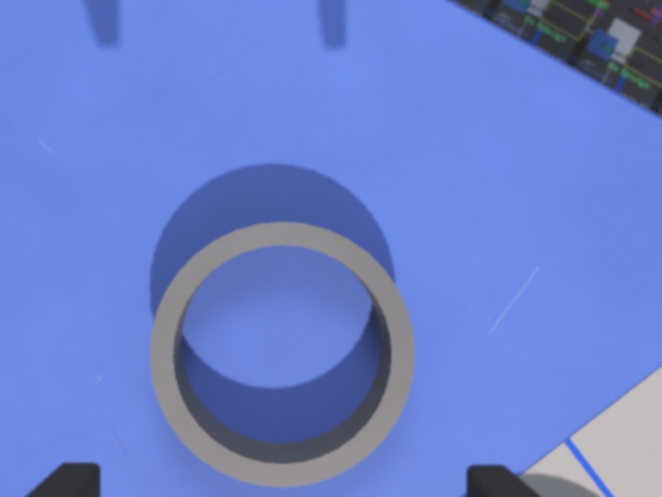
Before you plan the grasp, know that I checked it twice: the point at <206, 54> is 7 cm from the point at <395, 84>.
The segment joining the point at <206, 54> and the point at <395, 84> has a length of 7 cm.
